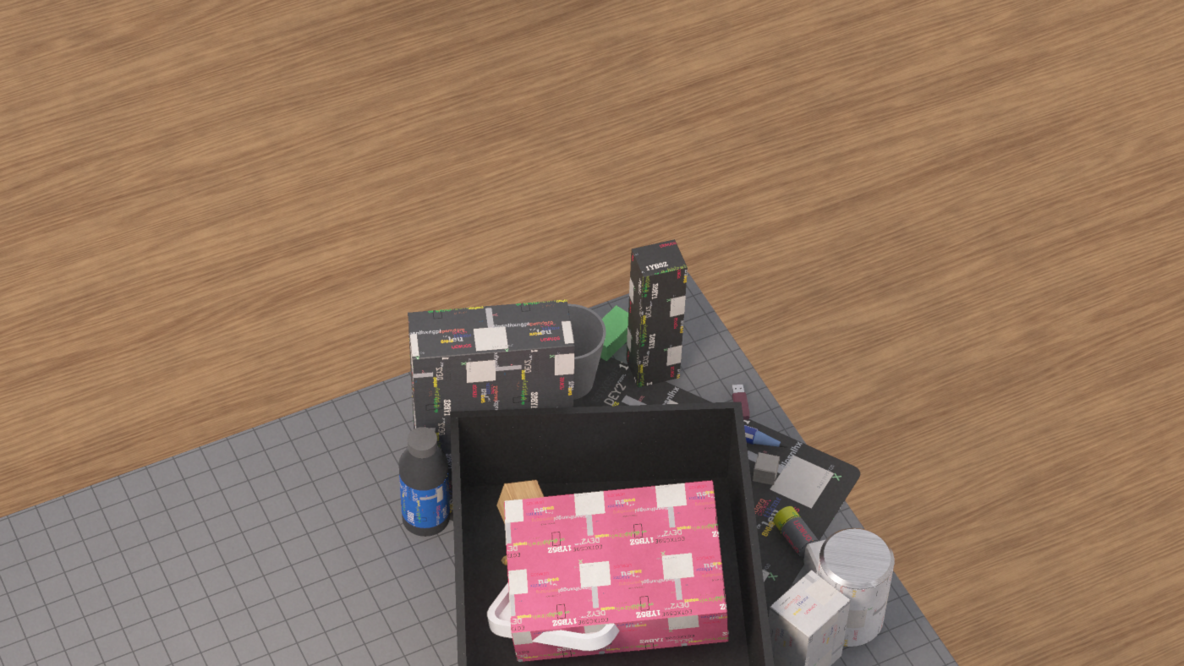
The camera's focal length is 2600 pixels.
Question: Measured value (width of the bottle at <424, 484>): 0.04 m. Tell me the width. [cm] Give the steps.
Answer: Real size ≈ 4.0 cm (your figure)
Answer: 4.0 cm
